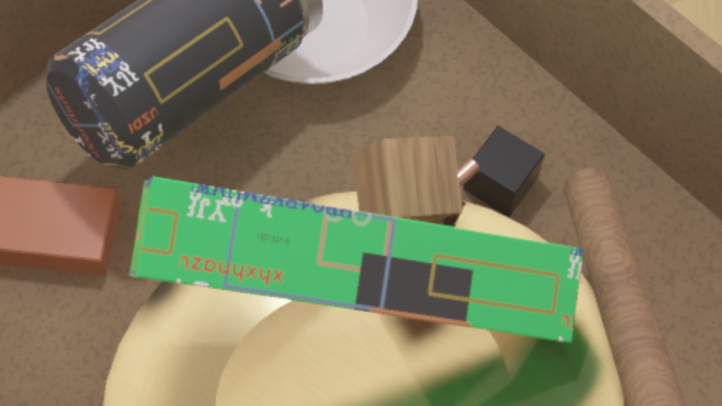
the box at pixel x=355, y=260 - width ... 4.3 cm
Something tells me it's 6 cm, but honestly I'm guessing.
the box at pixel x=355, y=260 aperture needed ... 4.3 cm
